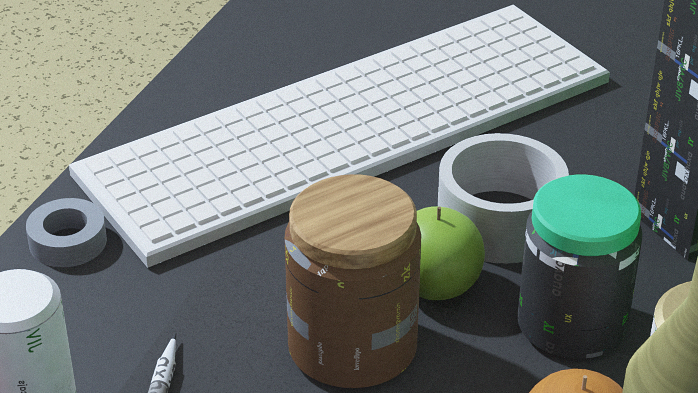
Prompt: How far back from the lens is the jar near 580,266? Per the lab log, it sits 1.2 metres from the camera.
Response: 1.2 metres

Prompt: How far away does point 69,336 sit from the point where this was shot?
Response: 1.295 metres

